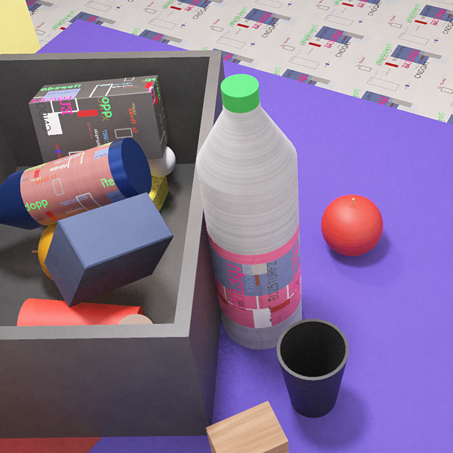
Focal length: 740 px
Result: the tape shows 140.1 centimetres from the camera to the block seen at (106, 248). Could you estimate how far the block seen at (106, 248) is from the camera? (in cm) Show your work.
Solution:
Distance ≈ 140.1 cm (from the question)
There's nothing to calculate: the depth is 140.1 cm.
